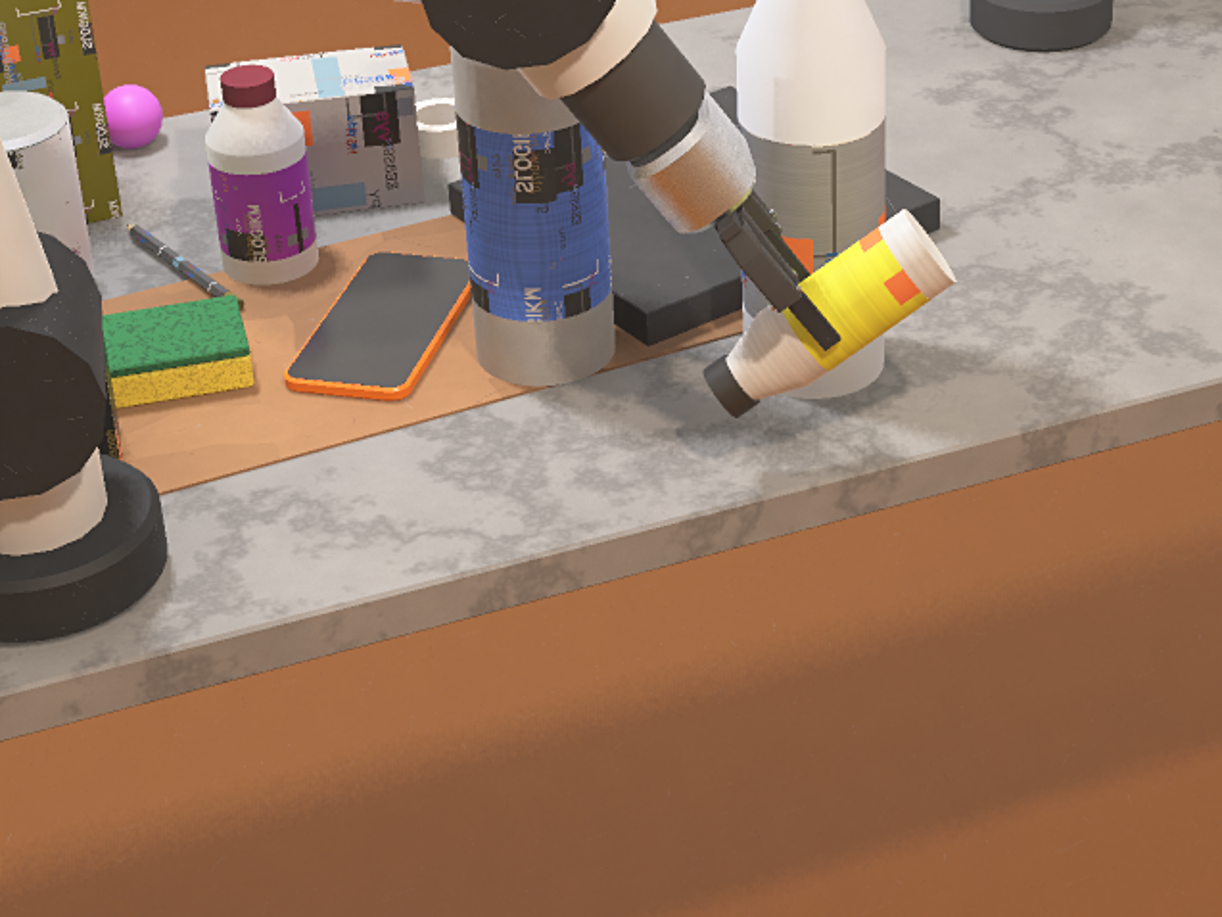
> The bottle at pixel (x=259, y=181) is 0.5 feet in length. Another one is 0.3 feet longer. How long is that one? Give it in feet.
0.8 feet.
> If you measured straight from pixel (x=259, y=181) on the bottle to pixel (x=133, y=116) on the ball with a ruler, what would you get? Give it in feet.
~0.8 feet.
